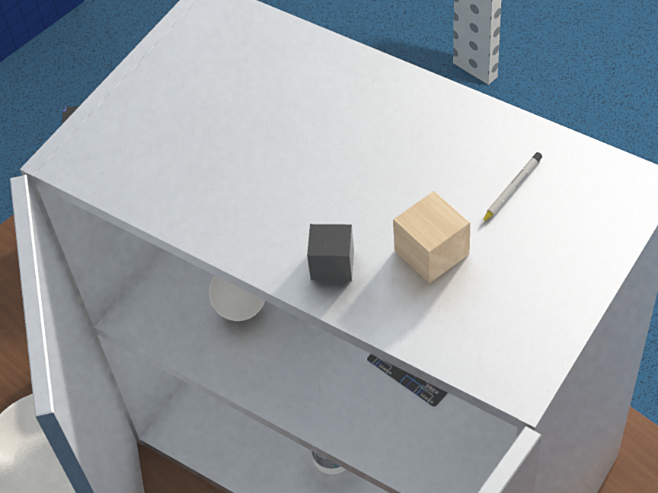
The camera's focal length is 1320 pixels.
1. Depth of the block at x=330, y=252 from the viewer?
102.6 cm
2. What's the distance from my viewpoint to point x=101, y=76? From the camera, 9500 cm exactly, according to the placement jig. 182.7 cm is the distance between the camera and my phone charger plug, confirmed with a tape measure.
Roughly 316.7 cm. The 9500 cm figure must have the wrong number or unit.
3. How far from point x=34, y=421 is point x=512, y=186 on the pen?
73.9 cm
